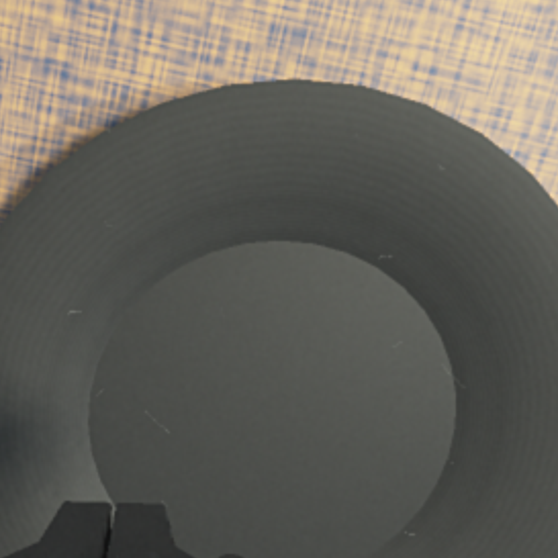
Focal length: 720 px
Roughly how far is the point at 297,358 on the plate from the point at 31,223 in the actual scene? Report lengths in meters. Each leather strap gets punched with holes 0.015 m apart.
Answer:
0.088 m
